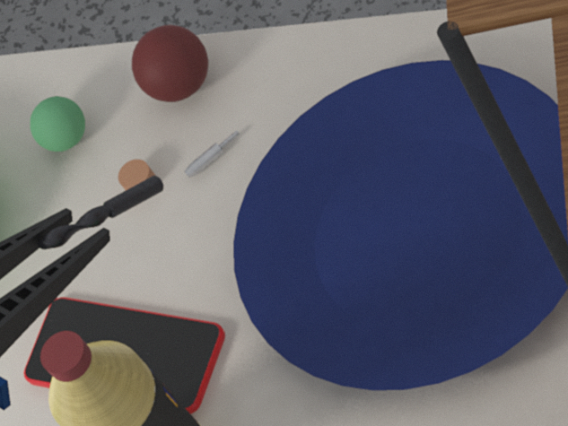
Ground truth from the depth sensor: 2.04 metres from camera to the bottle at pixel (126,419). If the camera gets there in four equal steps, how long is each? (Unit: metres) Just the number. 0.51
